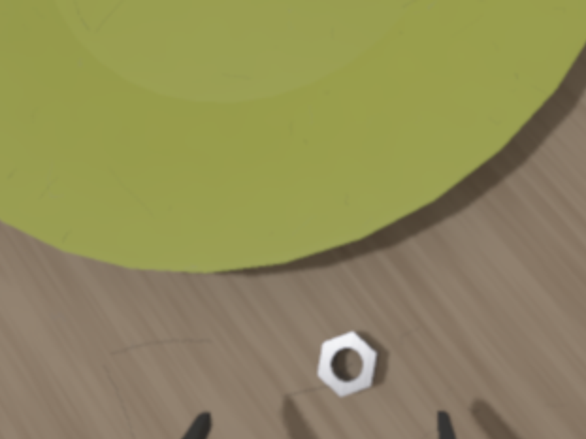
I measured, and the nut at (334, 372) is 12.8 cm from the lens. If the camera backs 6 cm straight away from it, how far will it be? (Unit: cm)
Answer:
That comes to 18.8 cm.
